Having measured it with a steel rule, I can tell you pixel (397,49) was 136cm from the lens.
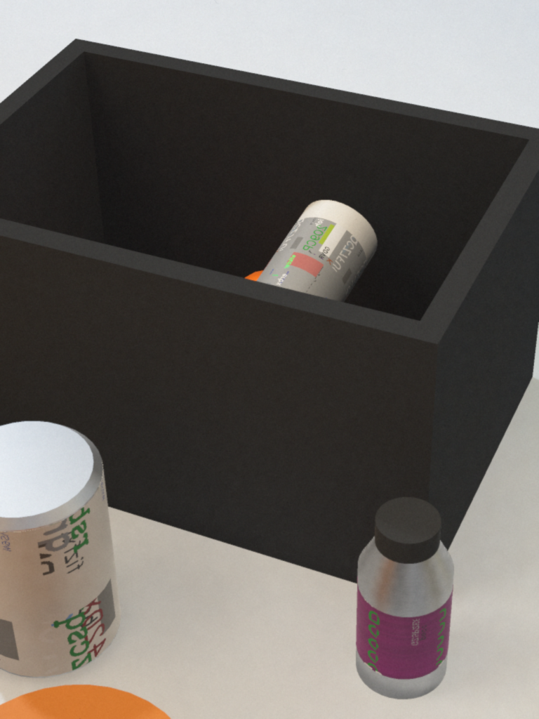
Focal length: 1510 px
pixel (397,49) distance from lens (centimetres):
136
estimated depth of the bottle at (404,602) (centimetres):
74
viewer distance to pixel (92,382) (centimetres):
85
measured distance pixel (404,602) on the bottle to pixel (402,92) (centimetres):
66
